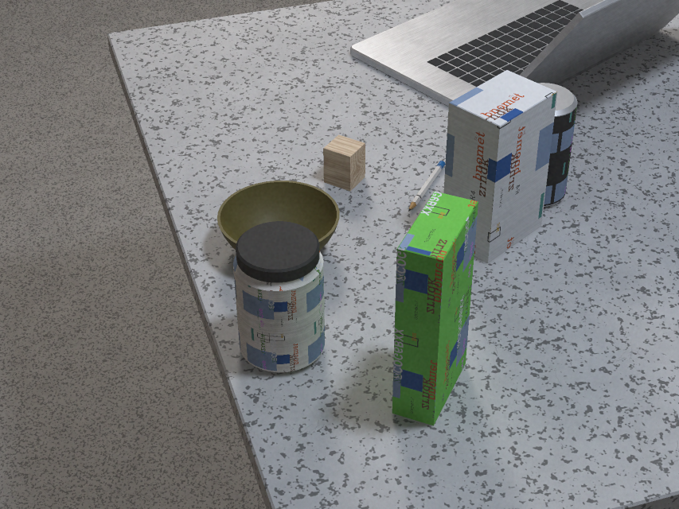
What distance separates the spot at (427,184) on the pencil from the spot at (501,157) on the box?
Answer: 18.5 cm
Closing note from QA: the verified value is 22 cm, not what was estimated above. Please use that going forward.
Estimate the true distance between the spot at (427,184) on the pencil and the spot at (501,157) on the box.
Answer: 22 cm
